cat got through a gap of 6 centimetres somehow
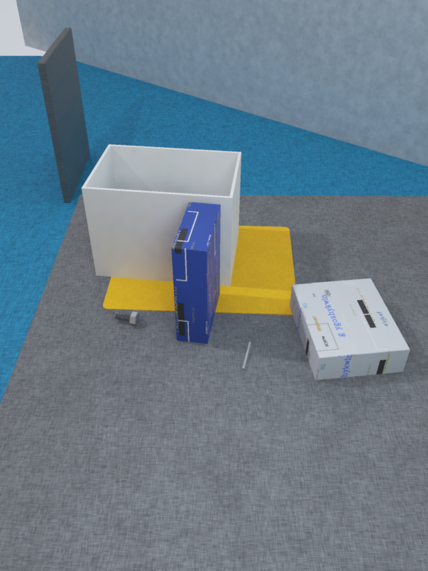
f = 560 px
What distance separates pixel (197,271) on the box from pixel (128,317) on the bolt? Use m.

0.22

